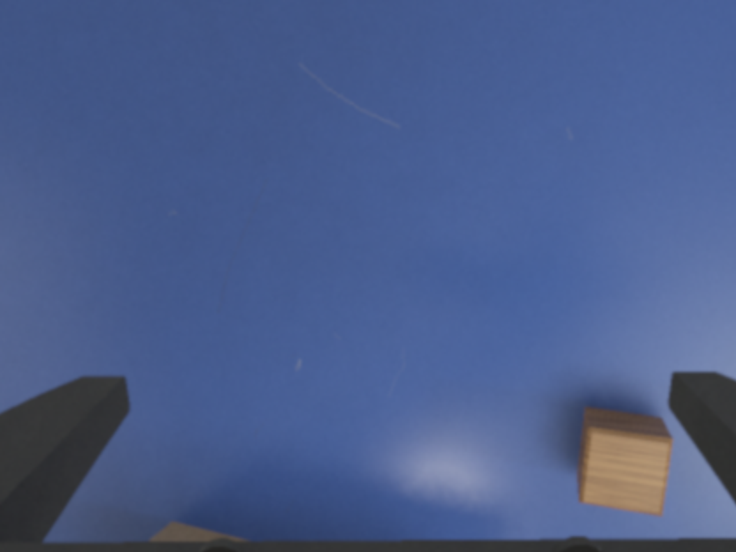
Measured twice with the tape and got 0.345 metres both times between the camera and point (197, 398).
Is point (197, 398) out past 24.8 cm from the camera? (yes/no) Yes
